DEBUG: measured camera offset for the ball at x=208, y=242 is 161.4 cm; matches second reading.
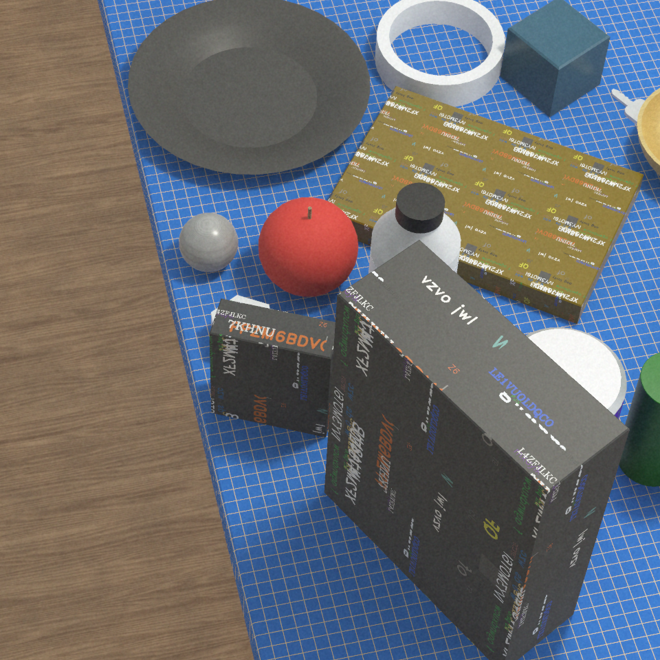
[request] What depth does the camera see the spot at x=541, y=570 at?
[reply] About 133.1 cm
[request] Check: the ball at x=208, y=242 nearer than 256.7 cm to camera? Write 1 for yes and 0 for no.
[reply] 1
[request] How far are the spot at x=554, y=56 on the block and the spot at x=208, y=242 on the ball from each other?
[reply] About 37.1 cm
